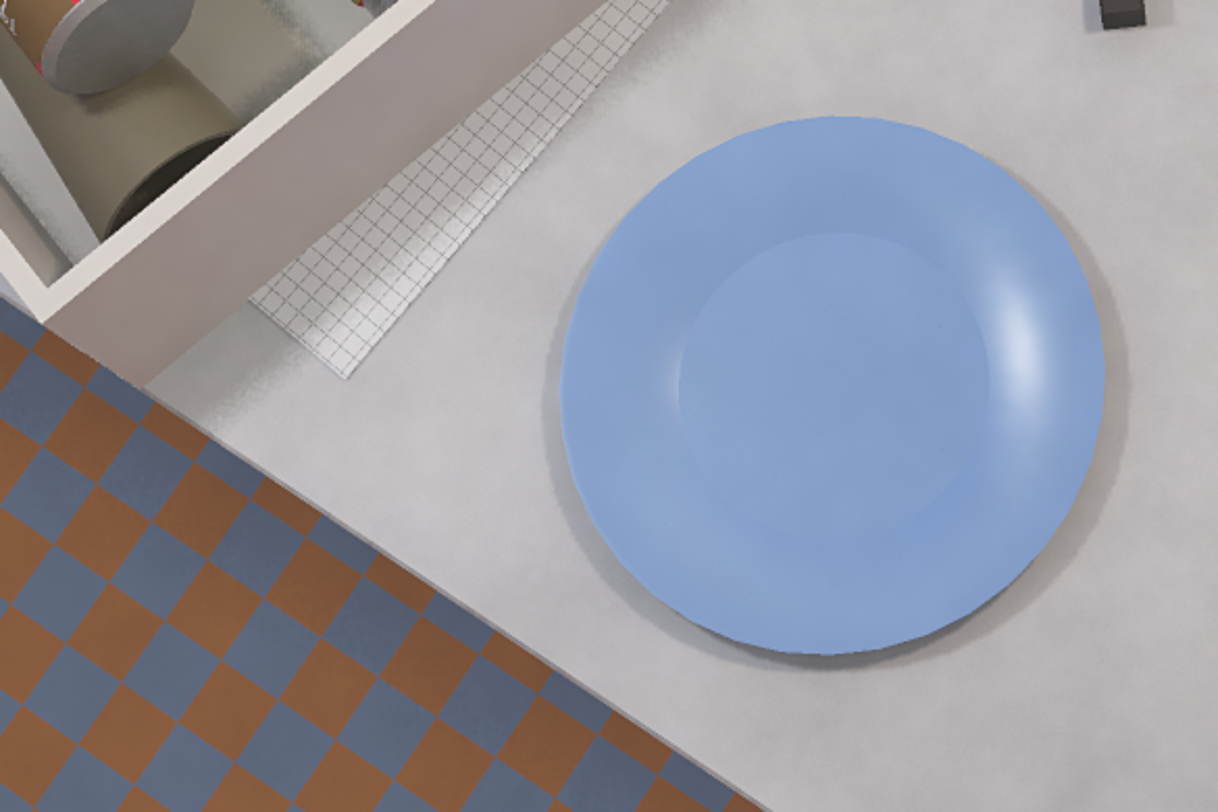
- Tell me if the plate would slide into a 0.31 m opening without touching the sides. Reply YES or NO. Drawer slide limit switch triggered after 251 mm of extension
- YES
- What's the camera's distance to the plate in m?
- 1.43 m
